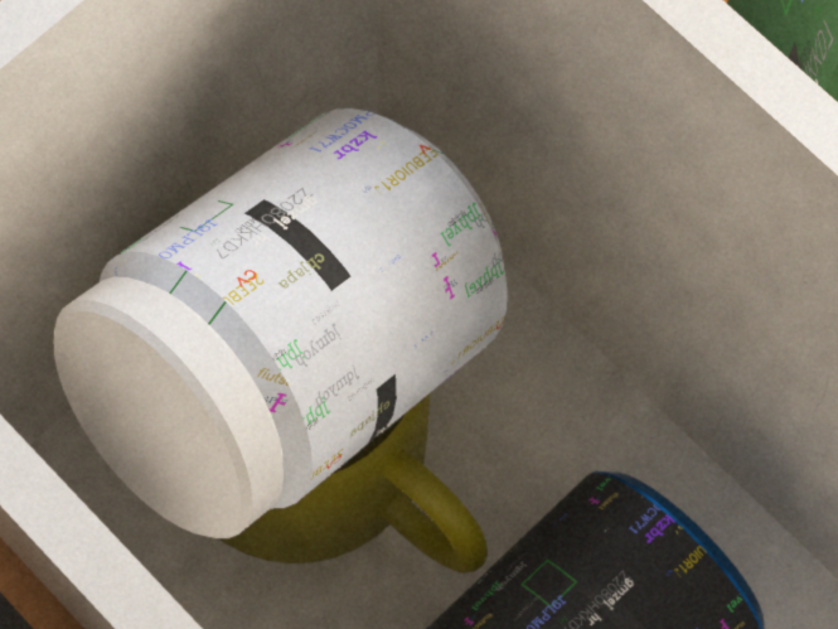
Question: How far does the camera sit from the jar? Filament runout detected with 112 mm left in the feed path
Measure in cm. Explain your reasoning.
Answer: Physical size ≈ 7.5 cm
Edge pixels: (191, 205), (378, 433)
Size in pixels = √((378 - 191)² + (433 - 205)²) = 295 px
Focal length ≈ 1980 px
Depth = focal length · physical size / size in pixels = 1980 · 7.5 / 295 = 50.3 cm
